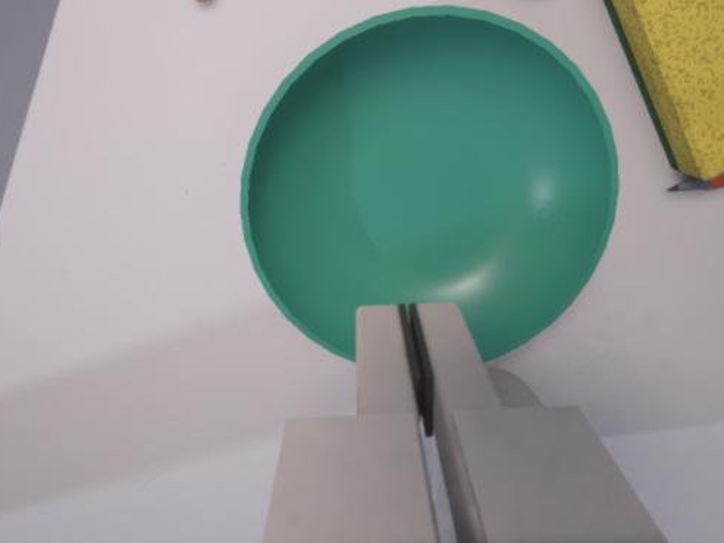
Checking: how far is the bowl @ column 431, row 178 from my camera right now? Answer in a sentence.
The range from the camera to the bowl @ column 431, row 178 is 0.224 metres.
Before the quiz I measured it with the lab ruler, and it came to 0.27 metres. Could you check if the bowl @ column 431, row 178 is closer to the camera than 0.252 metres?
No
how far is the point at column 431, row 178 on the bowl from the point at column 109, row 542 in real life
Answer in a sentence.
The point at column 431, row 178 on the bowl and the point at column 109, row 542 are 0.351 metres apart.
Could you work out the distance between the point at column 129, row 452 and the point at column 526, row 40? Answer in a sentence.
The Euclidean distance from the point at column 129, row 452 to the point at column 526, row 40 measures 0.344 metres.
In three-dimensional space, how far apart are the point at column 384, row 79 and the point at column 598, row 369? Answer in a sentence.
The direct distance between the point at column 384, row 79 and the point at column 598, row 369 works out to 0.229 metres.
